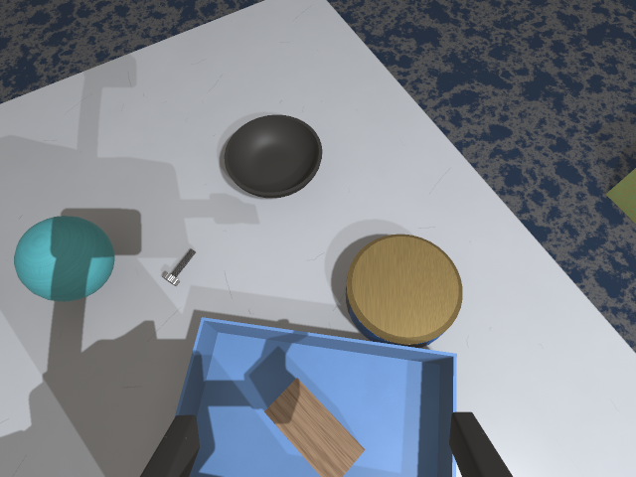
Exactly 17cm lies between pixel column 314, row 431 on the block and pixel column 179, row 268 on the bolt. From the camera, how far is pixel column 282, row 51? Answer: ~45.8cm
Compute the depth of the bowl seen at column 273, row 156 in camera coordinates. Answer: ~39.3cm
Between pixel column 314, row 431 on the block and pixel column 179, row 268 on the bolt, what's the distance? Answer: 17cm
